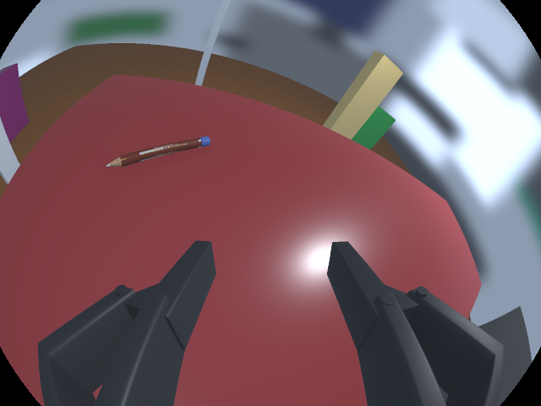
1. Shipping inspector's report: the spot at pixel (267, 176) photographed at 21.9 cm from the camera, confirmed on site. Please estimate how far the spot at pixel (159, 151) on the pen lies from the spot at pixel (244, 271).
14 cm
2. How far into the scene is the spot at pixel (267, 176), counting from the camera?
21.9 cm
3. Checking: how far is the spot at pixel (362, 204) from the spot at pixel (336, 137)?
19.6 cm
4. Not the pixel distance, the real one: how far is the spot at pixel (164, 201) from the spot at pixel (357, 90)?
202.3 cm
